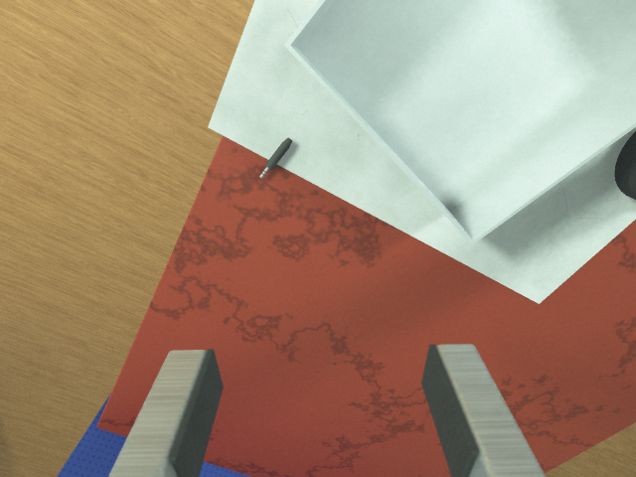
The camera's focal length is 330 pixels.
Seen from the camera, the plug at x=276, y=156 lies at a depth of 31 centimeters.
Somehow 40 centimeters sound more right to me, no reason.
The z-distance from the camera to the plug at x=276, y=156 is 31 centimeters.
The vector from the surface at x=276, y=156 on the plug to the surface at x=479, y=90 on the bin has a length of 19 centimeters.
